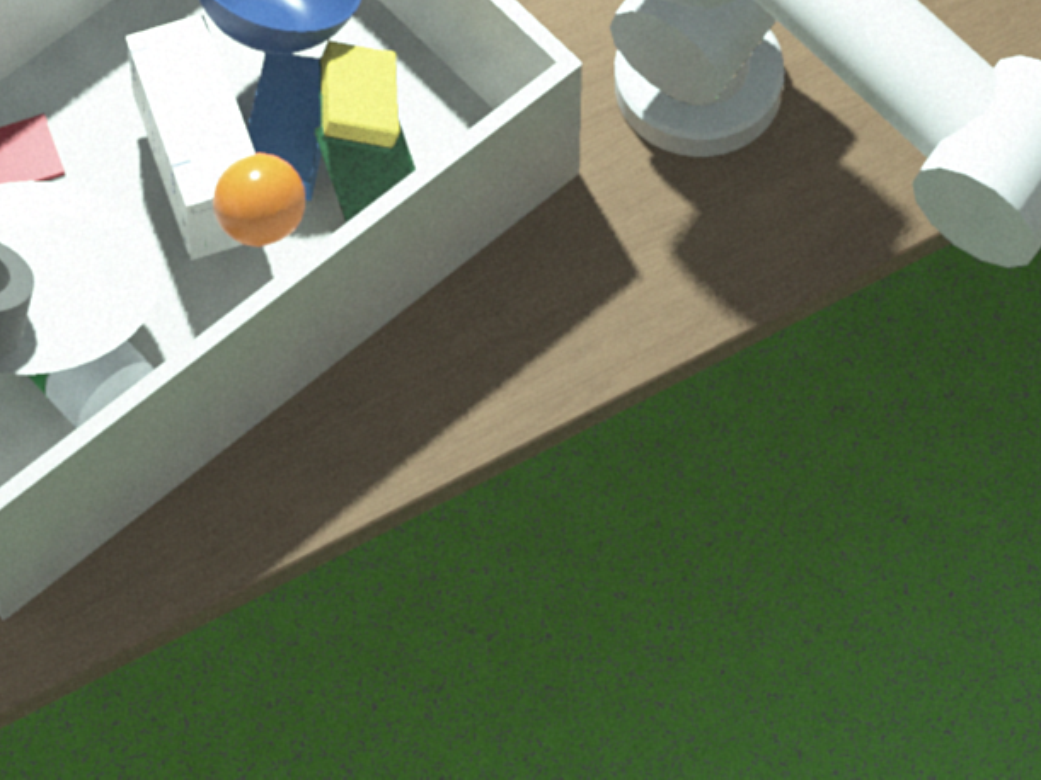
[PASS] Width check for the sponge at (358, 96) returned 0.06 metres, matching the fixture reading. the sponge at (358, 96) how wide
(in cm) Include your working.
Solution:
Actual size ≈ 6.0 cm (your figure)
There's nothing to calculate: the width is 6.0 cm.
